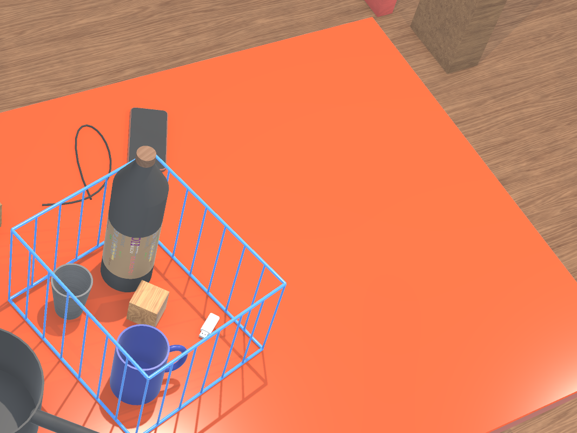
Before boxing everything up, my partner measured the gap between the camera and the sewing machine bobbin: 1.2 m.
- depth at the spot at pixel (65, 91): 3.4 m.
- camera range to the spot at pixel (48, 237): 2.1 m.
